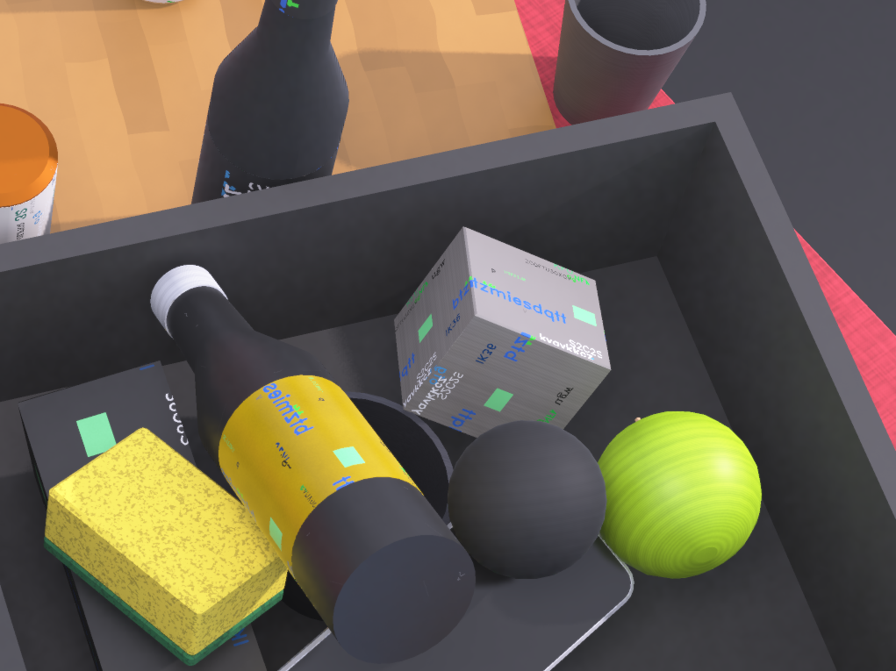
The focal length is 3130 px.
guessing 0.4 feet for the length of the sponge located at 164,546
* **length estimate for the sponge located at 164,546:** 0.3 feet
